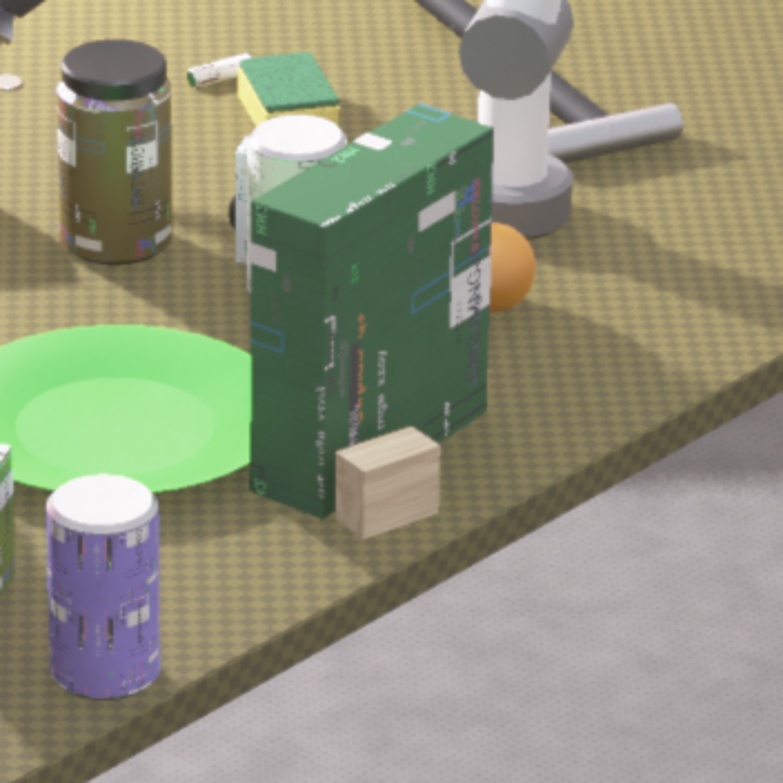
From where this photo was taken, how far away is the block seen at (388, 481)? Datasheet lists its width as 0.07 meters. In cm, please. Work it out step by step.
Real size = 7.0 cm (from the question)
Edge pixels: (337, 499), (438, 465)
Size in the image = sqrt((438 - 337)^2 + (499 - 465)^2) = 107 px
Focal length ≈ 5110 px
Distance from the camera = focal length * real size / size in the image = 5110 * 7.0 / 107 = 334.3 cm
